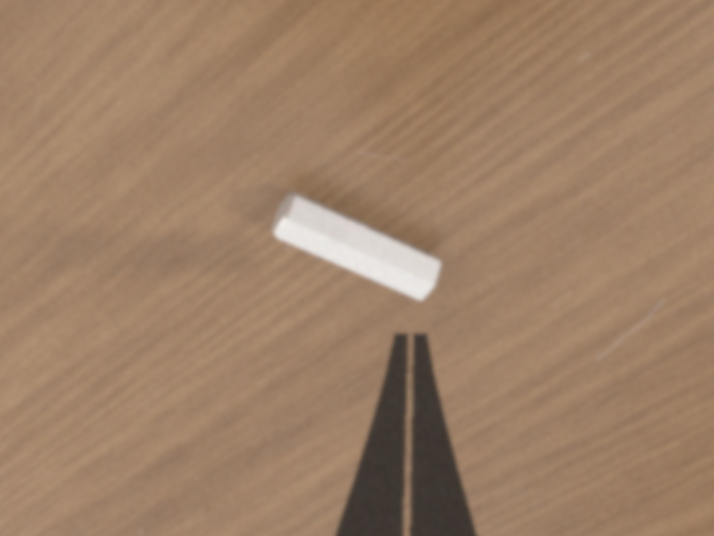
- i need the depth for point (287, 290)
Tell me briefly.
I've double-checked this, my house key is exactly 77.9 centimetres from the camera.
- 18.1 centimetres from the camera.
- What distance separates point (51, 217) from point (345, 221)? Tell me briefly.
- Around 5.5 centimetres.
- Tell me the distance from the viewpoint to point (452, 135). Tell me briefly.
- Its depth is about 15.4 centimetres.
